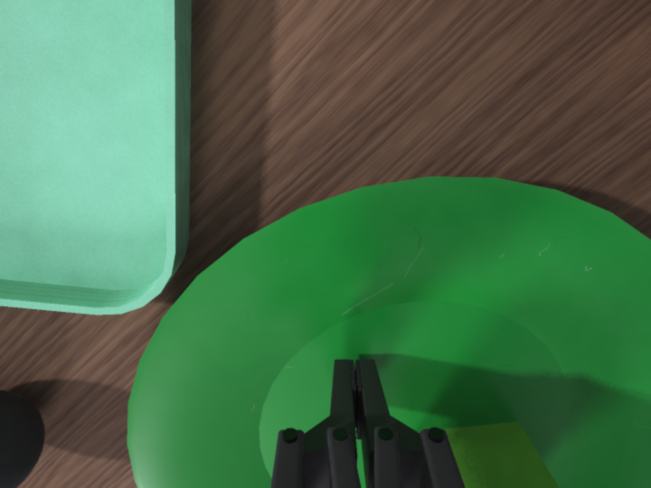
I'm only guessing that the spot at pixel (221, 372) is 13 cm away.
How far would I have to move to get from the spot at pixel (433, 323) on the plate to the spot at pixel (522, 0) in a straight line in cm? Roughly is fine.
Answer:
11 cm
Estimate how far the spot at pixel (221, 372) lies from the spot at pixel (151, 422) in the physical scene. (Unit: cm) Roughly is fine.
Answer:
4 cm
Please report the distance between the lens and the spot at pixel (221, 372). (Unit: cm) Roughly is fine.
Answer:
16 cm
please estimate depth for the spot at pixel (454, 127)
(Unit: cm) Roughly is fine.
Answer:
14 cm
